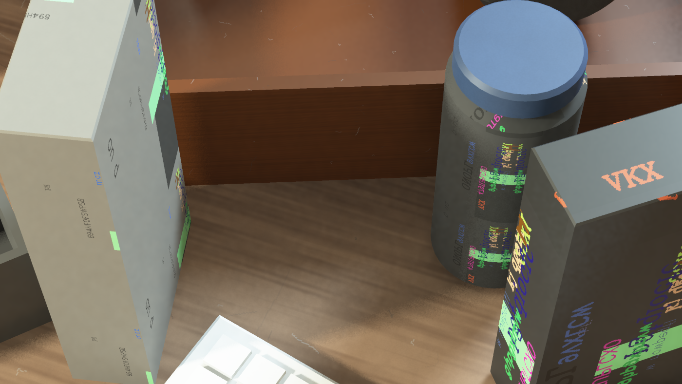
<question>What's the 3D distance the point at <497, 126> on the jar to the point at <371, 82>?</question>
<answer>~10.1 cm</answer>
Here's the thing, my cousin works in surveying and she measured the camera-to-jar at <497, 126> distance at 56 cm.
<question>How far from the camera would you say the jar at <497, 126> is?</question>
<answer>56 cm</answer>
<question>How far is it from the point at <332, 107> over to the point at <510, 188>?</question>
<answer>~10.8 cm</answer>
